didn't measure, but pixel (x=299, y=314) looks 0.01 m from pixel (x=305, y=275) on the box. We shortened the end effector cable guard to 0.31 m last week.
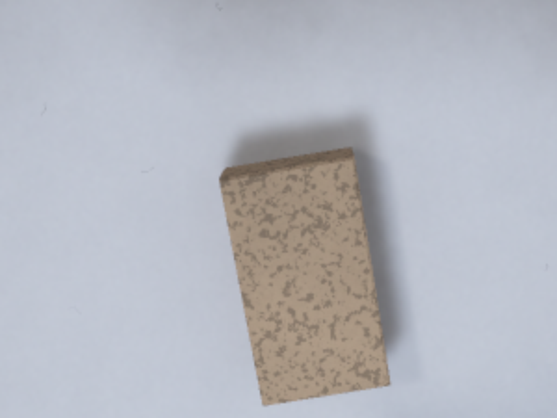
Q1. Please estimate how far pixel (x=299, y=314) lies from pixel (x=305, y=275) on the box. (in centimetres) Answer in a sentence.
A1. Measured in 3D, the distance from pixel (x=305, y=275) on the box to pixel (x=299, y=314) is 1.1 centimetres.

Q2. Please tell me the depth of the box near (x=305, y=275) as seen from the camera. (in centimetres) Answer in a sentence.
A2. Measured from the camera, the box near (x=305, y=275) is 26 centimetres away.

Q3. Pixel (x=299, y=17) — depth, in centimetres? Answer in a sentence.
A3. Seen from the camera, pixel (x=299, y=17) lies at a depth of 26.6 centimetres.

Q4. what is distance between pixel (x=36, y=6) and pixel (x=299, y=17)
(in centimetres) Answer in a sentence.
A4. The distance from pixel (x=36, y=6) to pixel (x=299, y=17) is 7.4 centimetres.

